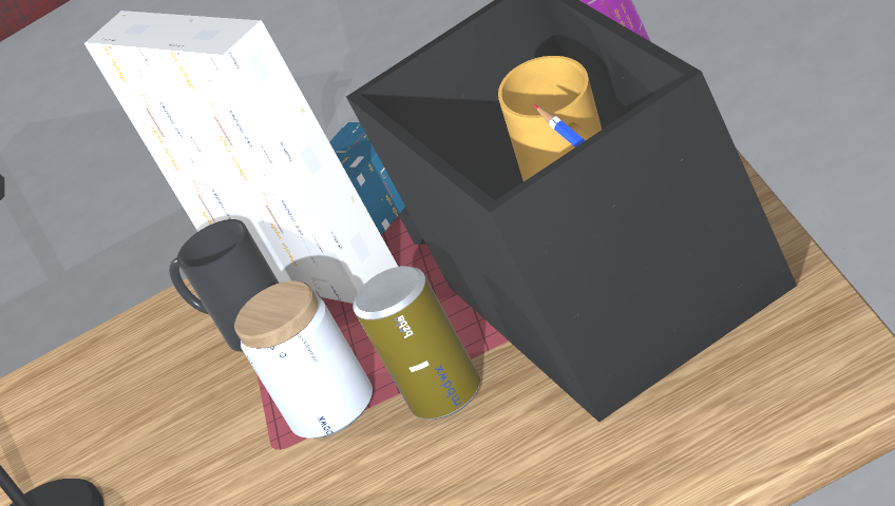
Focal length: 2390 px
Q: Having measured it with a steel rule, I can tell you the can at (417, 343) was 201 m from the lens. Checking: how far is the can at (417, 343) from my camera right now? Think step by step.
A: 201 m can't be right, so I'll go by the picture.
True size ~ 13.4 cm
Edge pixels: (378, 274), (455, 413)
Size in pixels = sqrt((455 - 378)**2 + (413 - 274)**2) = 159 px
Depth = focal length * true size / size in pixels = 2390 * 13.4 / 159 = 201.4 cm
